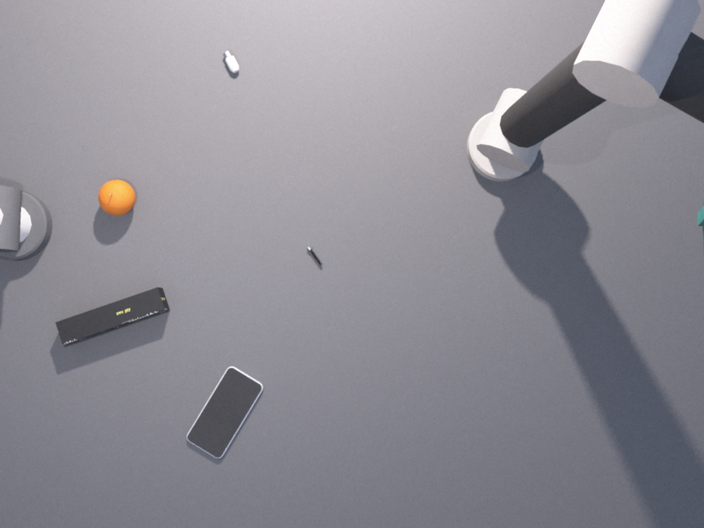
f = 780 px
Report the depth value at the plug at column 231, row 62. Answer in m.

about 1.48 m

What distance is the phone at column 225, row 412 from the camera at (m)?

about 1.44 m

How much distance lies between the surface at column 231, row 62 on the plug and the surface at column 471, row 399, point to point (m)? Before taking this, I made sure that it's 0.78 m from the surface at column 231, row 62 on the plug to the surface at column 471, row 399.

0.78 m

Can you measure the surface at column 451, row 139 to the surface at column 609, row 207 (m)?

about 0.33 m

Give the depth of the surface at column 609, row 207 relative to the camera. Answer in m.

about 1.47 m

